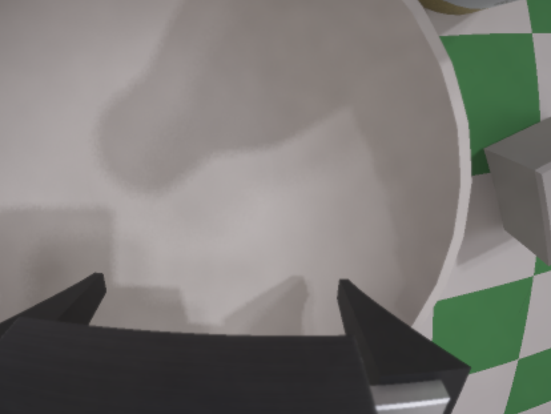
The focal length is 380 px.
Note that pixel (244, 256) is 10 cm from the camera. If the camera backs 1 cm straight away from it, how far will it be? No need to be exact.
11 cm.

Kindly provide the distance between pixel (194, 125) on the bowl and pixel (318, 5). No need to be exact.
4 cm.

